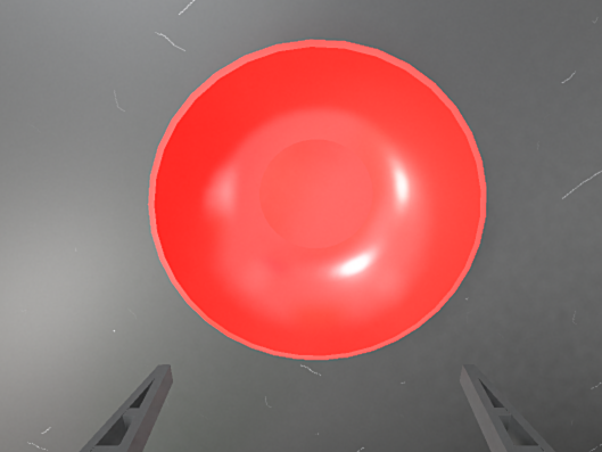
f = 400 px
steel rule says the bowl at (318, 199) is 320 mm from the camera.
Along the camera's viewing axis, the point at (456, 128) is 242 mm out.
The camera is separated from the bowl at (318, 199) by 320 mm.
